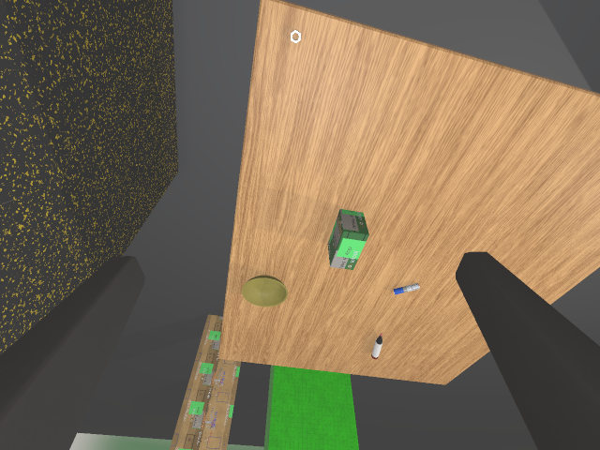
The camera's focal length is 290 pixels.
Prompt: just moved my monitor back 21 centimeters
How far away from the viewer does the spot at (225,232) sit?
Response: ~149.6 centimeters

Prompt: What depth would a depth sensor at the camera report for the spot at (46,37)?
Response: ~46.3 centimeters

